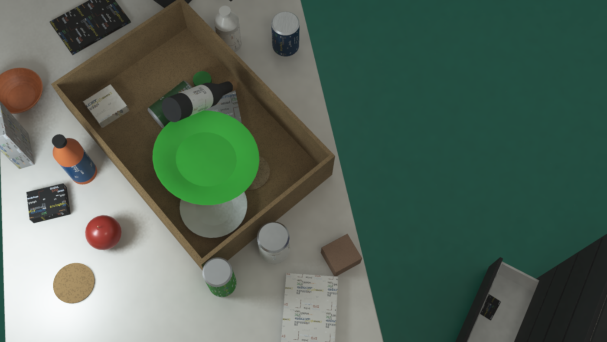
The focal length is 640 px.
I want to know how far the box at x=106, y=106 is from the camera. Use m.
approximately 1.66 metres

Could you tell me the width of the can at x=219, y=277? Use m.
approximately 0.06 metres

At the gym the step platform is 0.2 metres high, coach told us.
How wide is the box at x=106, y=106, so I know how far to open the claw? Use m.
approximately 0.08 metres

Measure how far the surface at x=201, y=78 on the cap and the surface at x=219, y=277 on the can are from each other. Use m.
approximately 0.57 metres

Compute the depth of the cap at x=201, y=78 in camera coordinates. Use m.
approximately 1.71 metres

